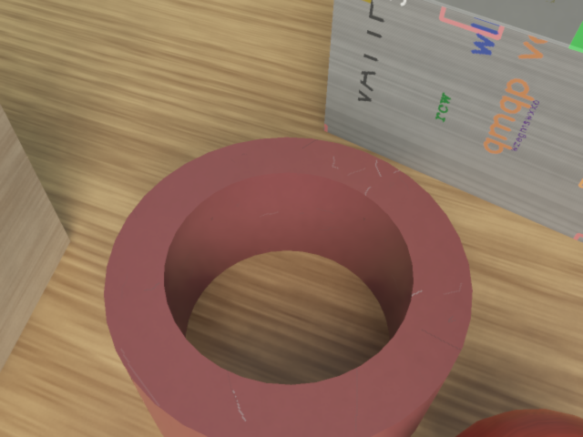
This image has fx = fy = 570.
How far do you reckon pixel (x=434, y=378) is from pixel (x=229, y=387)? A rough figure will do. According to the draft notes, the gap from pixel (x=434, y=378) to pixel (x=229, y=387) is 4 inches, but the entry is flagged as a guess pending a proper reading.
2 inches

